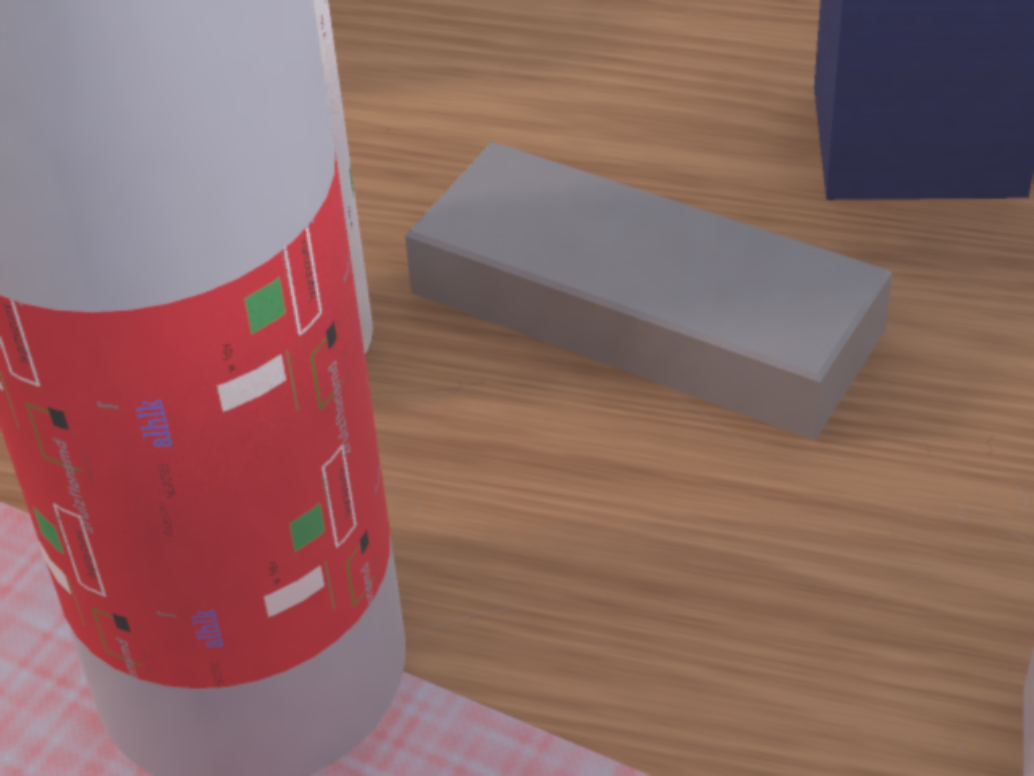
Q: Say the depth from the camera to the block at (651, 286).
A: Its depth is about 52.5 centimeters.
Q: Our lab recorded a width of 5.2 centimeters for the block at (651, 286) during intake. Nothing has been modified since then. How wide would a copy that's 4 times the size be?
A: That would be 20.8 centimeters.
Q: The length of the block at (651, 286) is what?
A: It's 13 centimeters long.
